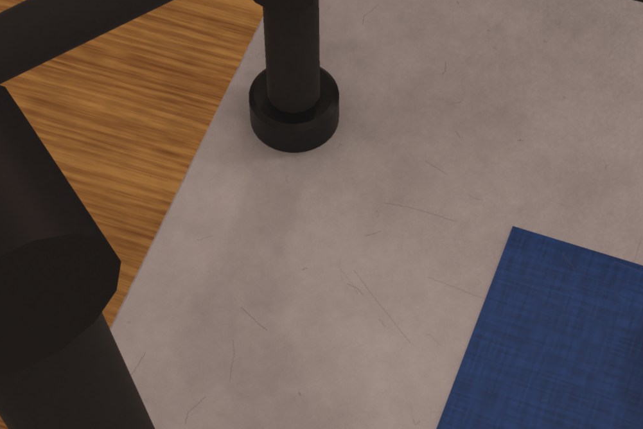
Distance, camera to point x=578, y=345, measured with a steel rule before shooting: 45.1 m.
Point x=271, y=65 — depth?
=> ~46.7 in
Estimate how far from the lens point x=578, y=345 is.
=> About 45.1 in, going by the photo. Is 45.1 m a typo?
